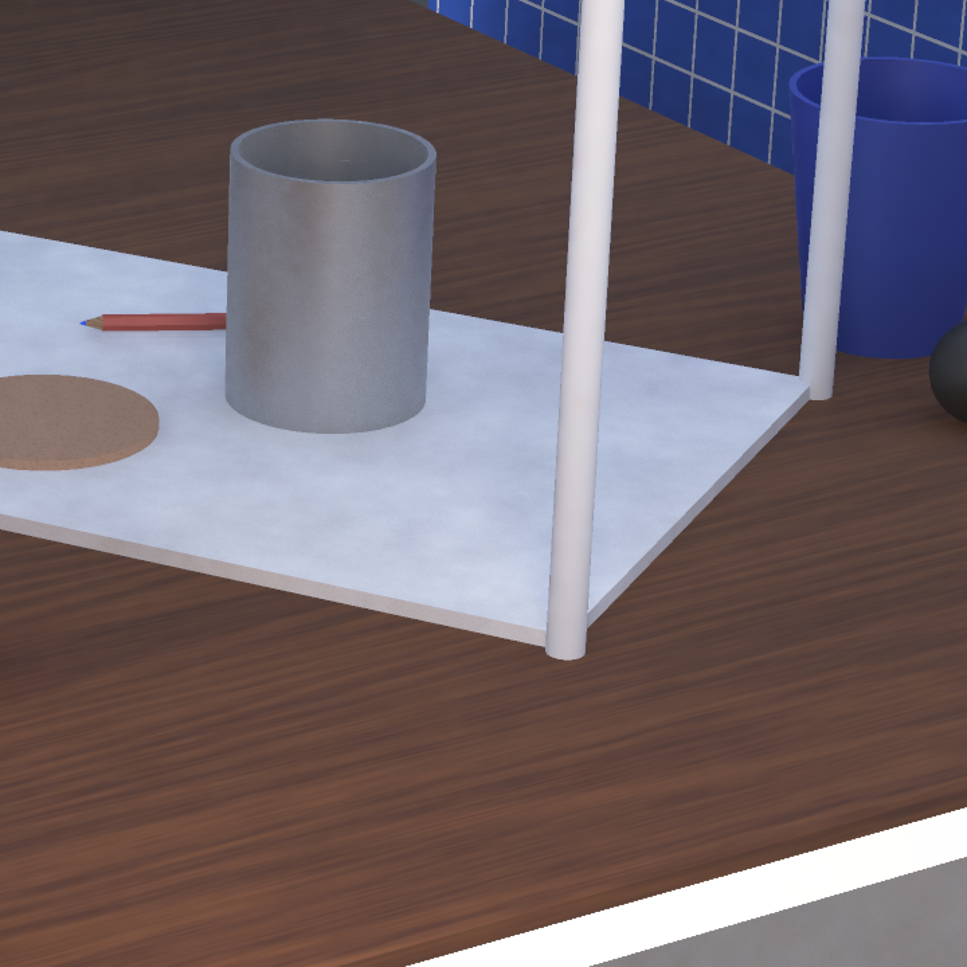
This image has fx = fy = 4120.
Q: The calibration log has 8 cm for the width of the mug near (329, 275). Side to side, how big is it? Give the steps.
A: Actual span ≈ 8.0 cm (your figure)
So the width is 8.0 cm.
